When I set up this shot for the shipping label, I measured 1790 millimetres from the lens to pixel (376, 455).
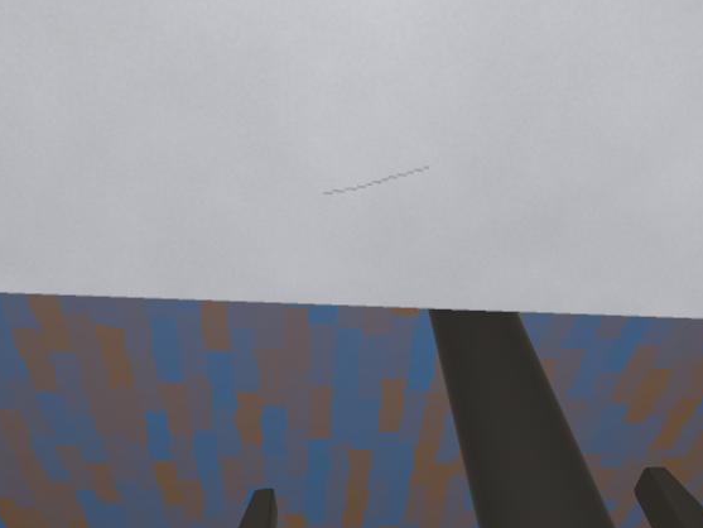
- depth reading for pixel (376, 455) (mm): 1790
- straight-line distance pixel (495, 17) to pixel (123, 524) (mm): 2325
